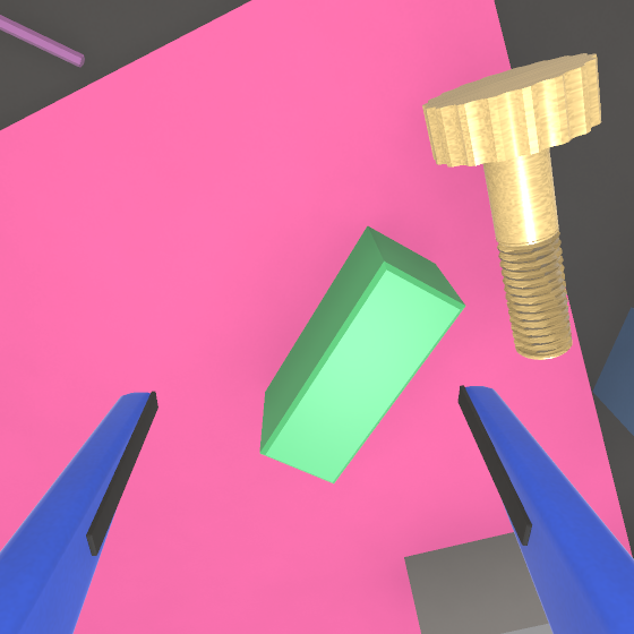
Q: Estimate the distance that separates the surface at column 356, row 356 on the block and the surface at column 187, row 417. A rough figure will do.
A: ~0.08 m
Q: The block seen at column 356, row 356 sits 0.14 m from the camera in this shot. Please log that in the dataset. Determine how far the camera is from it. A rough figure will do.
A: 0.14 m
